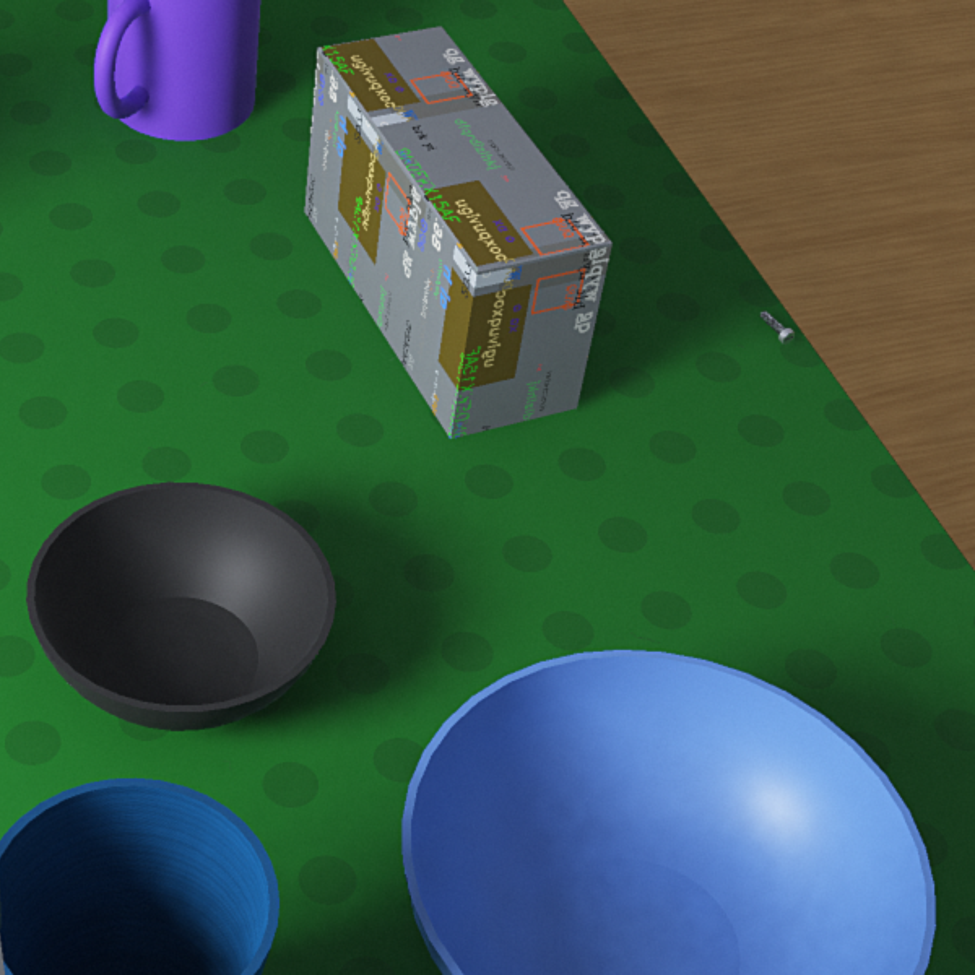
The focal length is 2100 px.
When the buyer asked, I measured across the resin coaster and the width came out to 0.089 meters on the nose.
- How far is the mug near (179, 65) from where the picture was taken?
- approx. 1.033 meters
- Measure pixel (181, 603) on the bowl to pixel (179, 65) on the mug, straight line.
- approx. 0.321 meters
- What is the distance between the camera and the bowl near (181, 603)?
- approx. 0.838 meters
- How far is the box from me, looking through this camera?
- approx. 0.873 meters
